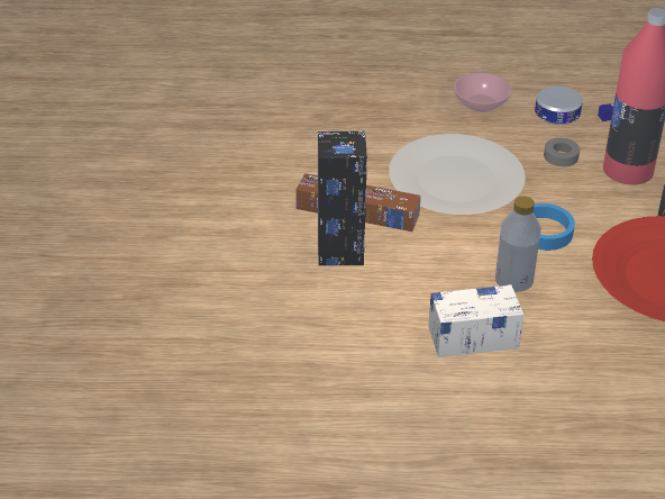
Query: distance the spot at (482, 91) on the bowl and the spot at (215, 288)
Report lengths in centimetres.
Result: approximately 73 centimetres
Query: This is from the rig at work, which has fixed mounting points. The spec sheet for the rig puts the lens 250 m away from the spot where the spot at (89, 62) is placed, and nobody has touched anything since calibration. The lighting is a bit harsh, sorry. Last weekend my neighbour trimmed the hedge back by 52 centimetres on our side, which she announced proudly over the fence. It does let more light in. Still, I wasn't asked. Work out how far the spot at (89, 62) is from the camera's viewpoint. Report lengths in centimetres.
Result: Roughly 250 centimetres. The 250 m figure must have the wrong number or unit.
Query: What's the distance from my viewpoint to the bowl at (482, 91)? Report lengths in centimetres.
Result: approximately 242 centimetres
